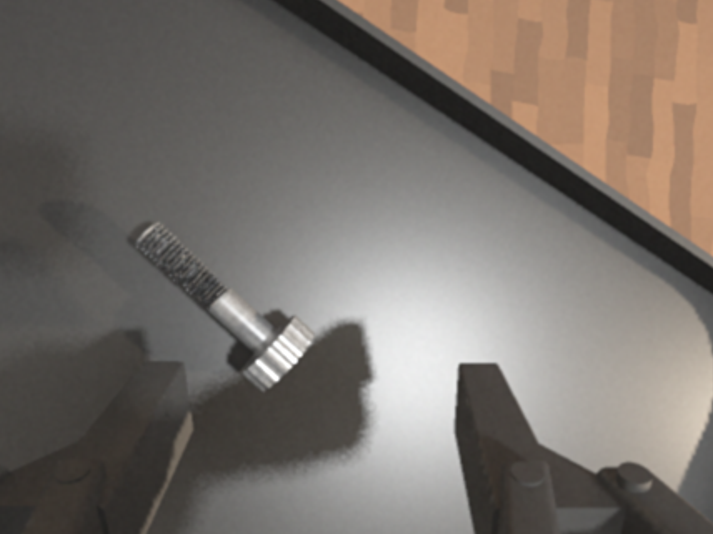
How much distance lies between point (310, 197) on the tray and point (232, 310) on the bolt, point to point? Estimated: 0.039 meters.
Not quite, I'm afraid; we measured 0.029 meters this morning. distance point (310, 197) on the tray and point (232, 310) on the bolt It comes to 0.029 meters.
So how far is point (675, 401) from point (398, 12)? Straight line: 0.108 meters.
